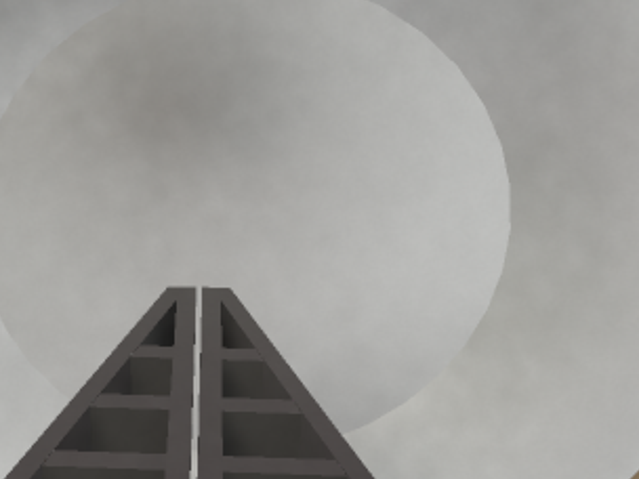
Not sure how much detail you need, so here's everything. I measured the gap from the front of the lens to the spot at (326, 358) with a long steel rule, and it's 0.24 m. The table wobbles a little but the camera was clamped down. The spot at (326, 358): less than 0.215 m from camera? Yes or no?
no
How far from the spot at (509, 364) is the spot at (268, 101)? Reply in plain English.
It comes to 0.082 m.
